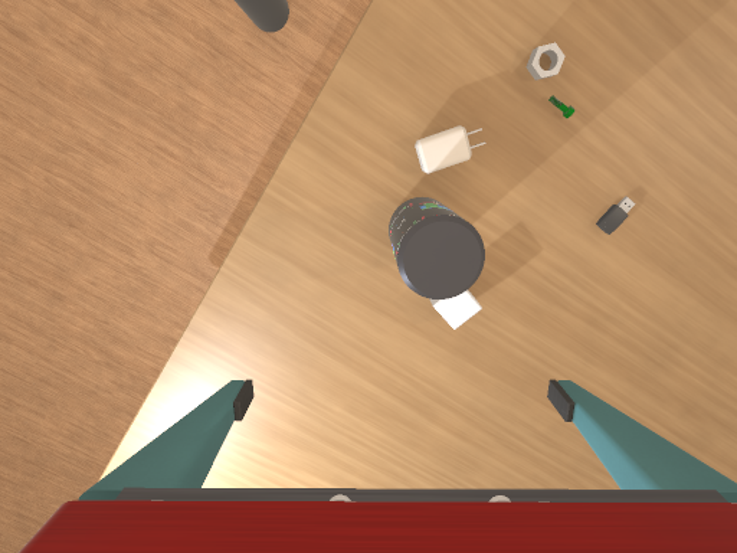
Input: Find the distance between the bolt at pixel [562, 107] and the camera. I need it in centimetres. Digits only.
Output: 37.6
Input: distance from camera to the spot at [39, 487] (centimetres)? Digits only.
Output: 131.9
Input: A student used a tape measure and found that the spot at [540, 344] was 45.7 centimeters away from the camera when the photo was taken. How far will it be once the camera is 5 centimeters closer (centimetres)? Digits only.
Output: 40.7
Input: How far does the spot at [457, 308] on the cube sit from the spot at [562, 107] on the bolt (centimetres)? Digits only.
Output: 21.2
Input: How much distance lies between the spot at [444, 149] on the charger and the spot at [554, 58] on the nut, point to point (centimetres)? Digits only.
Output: 12.6
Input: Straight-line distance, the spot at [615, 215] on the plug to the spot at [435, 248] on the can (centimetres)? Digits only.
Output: 23
